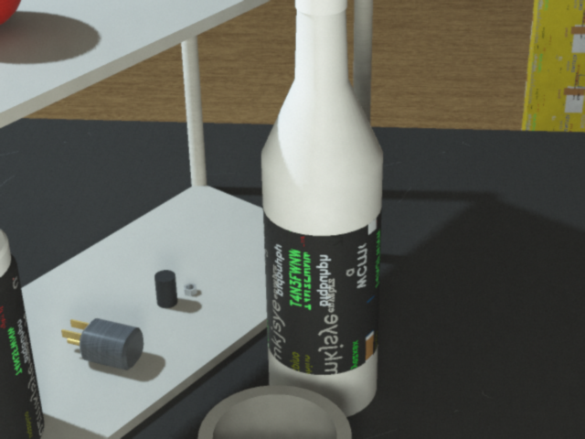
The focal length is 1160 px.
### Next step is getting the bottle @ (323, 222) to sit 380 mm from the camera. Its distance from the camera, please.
about 708 mm

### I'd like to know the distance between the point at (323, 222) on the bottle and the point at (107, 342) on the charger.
about 202 mm

